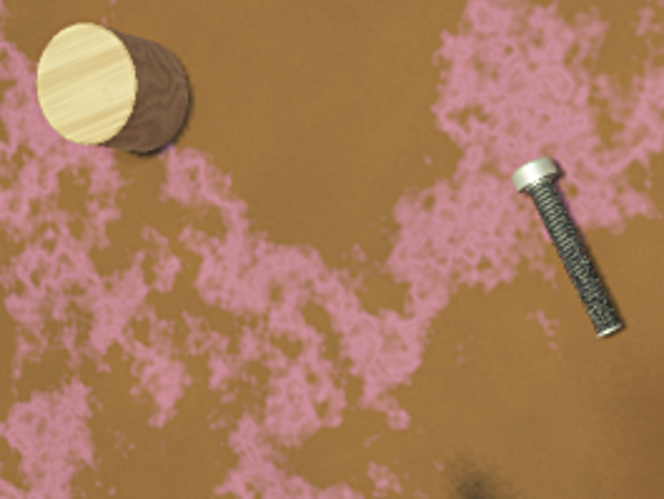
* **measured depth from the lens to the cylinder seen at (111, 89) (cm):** 25
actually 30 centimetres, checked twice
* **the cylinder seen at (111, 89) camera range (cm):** 30
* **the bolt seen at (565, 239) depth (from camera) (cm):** 26
